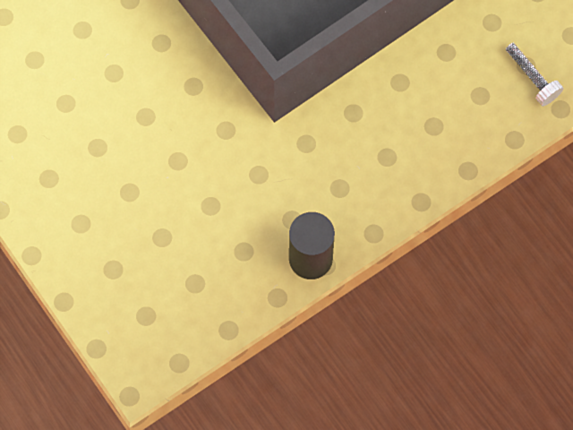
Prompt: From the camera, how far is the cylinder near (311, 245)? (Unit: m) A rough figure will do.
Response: 1.5 metres

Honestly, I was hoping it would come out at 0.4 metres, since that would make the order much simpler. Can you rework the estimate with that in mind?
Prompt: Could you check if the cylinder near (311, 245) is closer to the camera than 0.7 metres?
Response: no

